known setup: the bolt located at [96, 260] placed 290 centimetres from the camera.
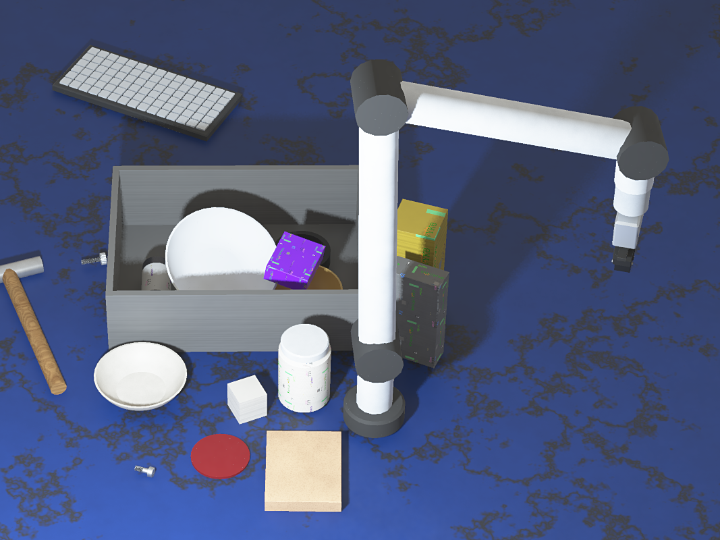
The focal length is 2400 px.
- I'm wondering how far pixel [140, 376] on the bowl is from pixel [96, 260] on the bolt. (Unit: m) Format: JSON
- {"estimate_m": 0.2}
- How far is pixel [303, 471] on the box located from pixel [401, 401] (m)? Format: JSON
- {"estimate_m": 0.15}
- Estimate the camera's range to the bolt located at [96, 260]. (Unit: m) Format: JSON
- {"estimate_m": 2.9}
